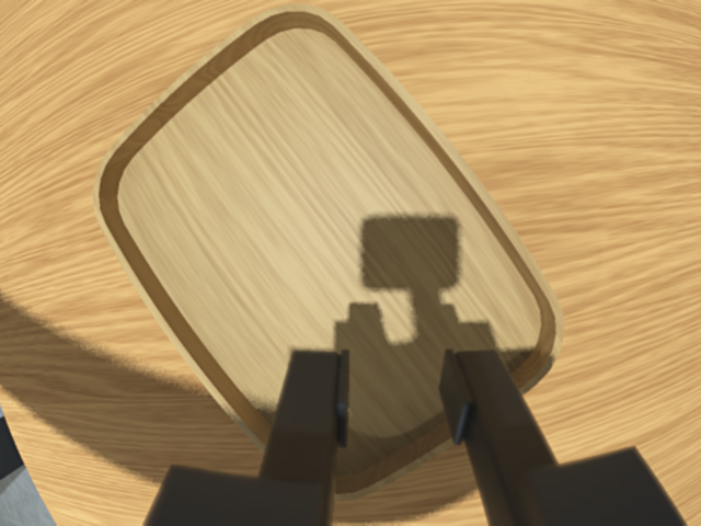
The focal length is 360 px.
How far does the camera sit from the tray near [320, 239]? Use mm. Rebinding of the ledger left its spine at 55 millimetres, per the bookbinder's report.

175 millimetres

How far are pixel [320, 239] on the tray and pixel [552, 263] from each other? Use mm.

121 millimetres

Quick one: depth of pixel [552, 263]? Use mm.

171 millimetres

